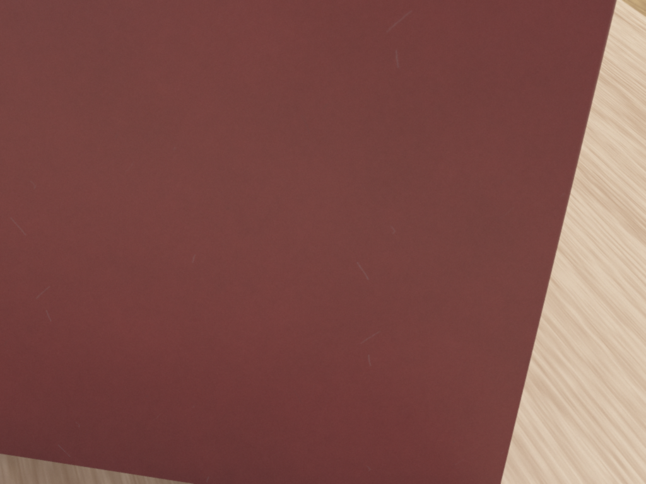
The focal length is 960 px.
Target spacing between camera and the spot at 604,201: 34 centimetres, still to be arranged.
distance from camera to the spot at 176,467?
23.1 centimetres
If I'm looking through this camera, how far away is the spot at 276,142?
16.9 centimetres
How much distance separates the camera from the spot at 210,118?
16.8 centimetres
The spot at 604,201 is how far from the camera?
33.3 centimetres
